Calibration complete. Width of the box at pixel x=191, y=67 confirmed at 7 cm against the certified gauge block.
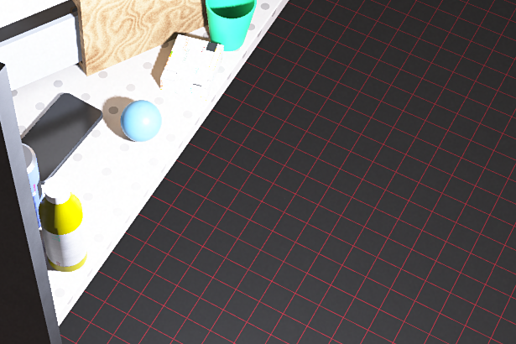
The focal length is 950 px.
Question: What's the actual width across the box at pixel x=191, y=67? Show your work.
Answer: Physical span ≈ 7.0 cm (given)
Answer: 7.0 cm
